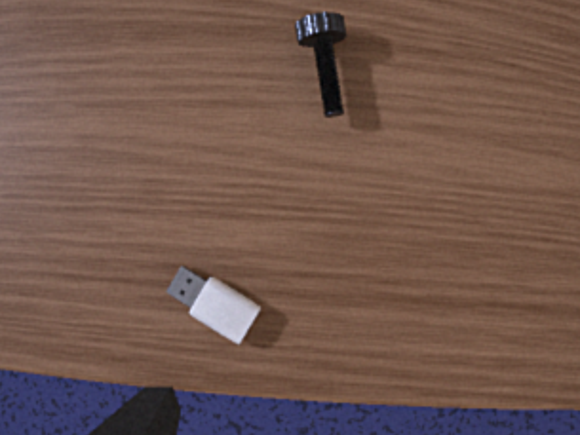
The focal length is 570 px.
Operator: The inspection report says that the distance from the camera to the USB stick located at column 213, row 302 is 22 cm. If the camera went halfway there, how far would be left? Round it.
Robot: 11 cm
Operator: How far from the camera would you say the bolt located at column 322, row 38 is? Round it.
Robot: 22 cm
